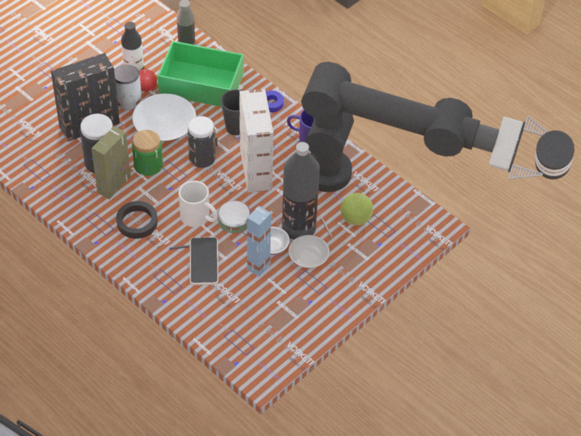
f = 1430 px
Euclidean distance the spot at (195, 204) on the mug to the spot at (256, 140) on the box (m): 0.22
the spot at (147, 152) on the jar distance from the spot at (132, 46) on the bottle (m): 0.37
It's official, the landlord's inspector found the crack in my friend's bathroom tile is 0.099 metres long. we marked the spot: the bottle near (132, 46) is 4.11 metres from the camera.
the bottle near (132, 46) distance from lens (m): 4.11
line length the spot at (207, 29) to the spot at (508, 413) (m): 2.01
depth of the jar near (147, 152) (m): 3.89
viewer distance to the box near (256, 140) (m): 3.77
